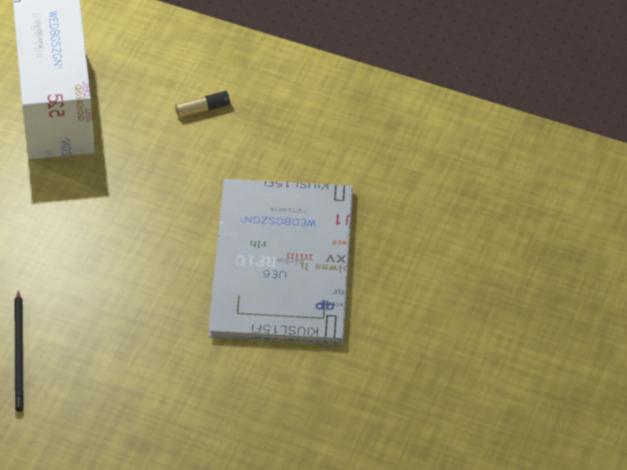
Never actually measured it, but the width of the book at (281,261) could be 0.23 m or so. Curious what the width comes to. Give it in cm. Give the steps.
Depth: about 233.1 cm
Edge pixels: (216, 257), (347, 265)
Size in pixels = sqrt((347 - 216)^2 + (265 - 257)^2) = 131 px
Focal length: about 2640 px
True size = depth * size in pixels / focal length = 233.1 * 131 / 2640 = 11.6 cm
